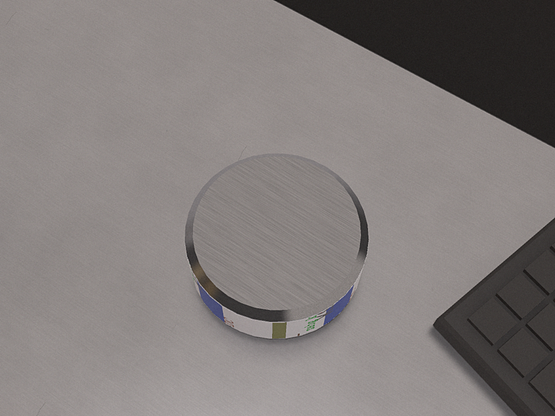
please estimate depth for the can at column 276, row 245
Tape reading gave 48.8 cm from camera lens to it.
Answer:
48.8 cm.
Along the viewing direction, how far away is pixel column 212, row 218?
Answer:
49.6 cm.
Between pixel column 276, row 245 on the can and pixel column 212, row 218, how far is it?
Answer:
4.5 cm.
